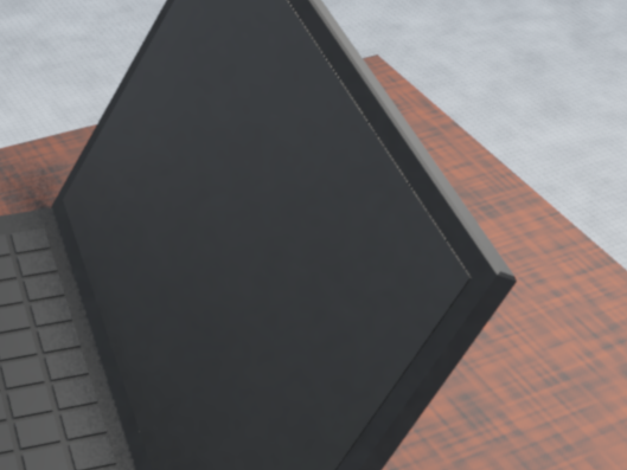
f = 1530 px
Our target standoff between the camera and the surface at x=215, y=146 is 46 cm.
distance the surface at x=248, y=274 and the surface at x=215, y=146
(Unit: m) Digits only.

0.075

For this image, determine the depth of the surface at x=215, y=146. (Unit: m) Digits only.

0.631

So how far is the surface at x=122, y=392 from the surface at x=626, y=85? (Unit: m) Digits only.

1.575

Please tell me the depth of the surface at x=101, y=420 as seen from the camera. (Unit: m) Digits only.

0.632

